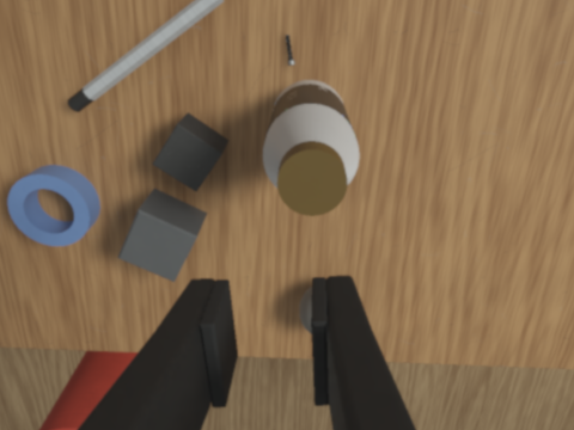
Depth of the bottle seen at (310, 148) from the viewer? Around 203 mm.
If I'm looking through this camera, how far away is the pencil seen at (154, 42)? Around 294 mm.
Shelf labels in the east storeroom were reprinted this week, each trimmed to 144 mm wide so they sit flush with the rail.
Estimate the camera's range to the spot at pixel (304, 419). Around 1490 mm.
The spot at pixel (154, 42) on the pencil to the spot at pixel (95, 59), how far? Around 42 mm.
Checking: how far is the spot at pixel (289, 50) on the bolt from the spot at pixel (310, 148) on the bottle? Around 119 mm.
